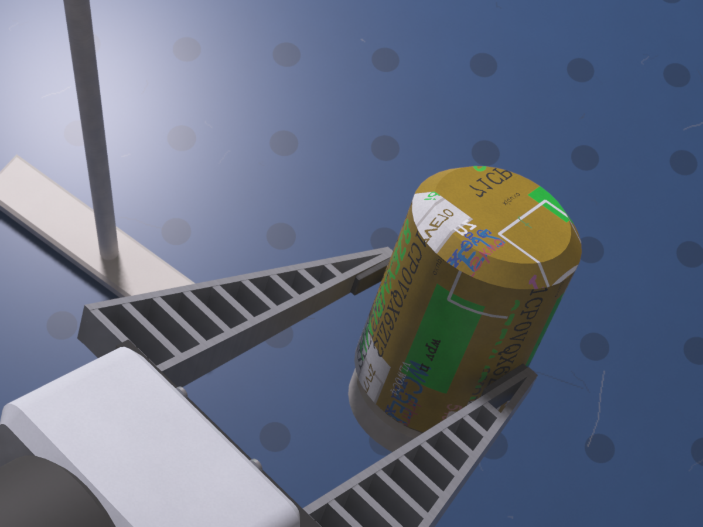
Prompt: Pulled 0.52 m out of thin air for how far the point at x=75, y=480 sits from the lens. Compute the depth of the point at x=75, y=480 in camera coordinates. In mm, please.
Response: 448 millimeters.

